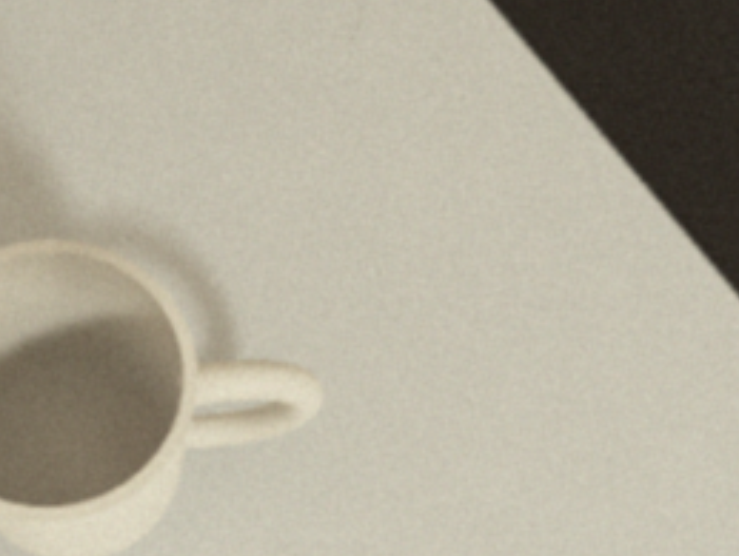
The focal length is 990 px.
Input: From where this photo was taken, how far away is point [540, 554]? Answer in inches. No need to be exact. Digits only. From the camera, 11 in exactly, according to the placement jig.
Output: 11
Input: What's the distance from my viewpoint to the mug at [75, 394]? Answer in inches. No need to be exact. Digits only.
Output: 10
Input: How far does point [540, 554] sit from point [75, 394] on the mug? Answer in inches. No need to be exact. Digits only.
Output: 5
